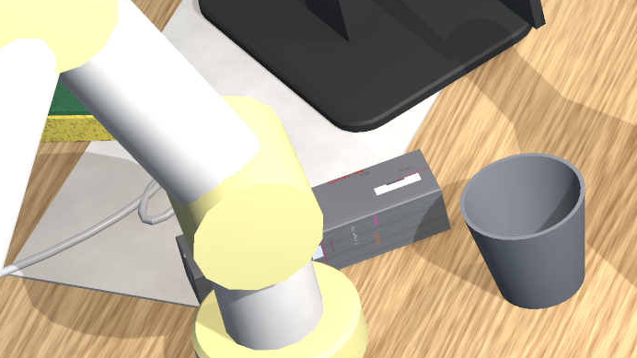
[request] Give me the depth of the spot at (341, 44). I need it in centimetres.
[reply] 366
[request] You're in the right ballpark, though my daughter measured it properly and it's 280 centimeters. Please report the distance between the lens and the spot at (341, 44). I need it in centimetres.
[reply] 280
